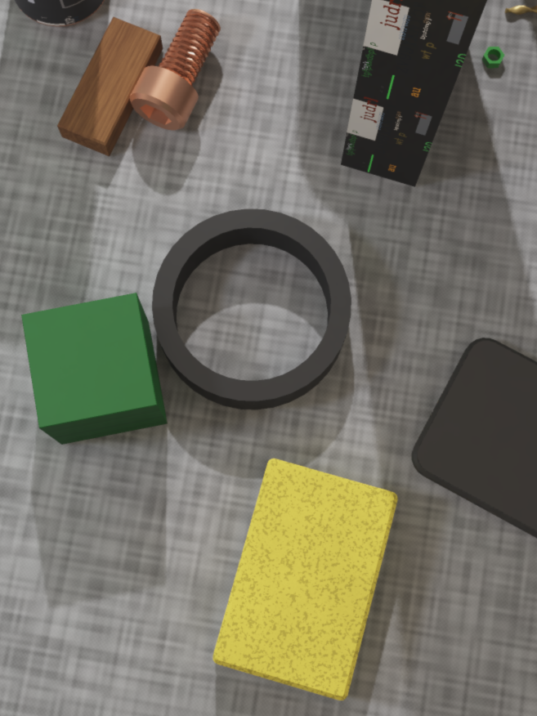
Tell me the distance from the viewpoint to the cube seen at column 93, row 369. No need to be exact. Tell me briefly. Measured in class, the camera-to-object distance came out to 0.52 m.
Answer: That's 0.52 m.
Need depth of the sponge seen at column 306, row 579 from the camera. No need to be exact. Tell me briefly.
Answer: It's 0.53 m away.
